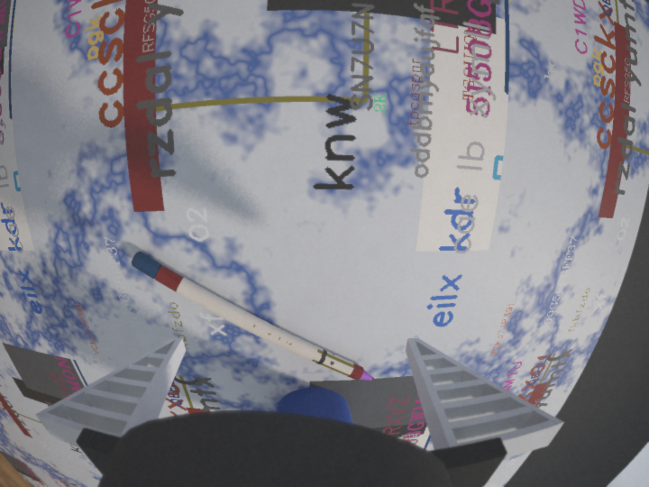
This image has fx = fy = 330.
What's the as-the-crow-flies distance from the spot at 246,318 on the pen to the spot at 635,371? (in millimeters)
Roughly 2702 mm
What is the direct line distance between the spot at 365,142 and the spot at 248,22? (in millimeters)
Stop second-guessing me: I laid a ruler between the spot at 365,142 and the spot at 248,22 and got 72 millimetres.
72 mm
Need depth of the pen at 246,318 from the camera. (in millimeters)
Roughly 157 mm
